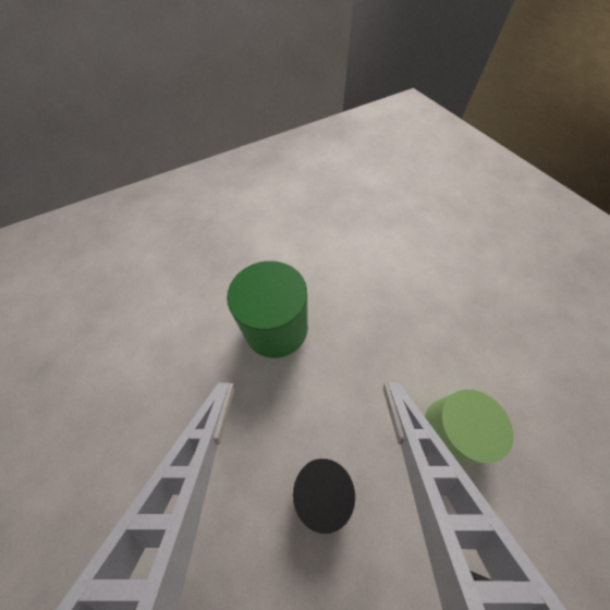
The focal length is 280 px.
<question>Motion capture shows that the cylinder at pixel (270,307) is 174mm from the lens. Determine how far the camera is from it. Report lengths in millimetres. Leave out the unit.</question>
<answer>174</answer>
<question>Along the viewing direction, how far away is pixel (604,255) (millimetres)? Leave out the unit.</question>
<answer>258</answer>
